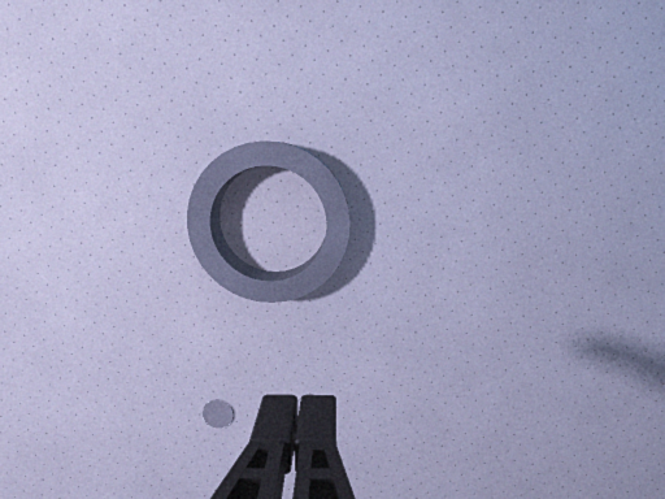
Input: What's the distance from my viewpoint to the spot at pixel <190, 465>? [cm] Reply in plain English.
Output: Maybe 35.9cm.
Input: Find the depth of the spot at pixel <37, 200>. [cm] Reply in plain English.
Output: I'd estimate 31.3cm.
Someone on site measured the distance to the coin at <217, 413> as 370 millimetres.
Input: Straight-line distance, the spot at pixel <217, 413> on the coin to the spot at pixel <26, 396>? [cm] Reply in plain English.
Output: 16.1cm
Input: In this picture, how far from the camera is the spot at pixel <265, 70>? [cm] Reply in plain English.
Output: The depth is 31.1cm.
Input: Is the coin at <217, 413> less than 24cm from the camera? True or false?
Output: false
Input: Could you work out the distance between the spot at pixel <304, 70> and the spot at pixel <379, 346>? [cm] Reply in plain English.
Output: 21.5cm
